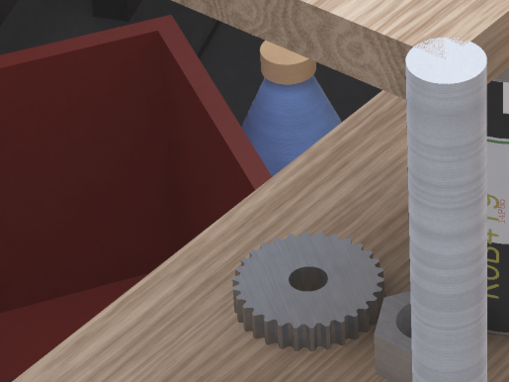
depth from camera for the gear 36in.
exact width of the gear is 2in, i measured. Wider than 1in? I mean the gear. Yes.
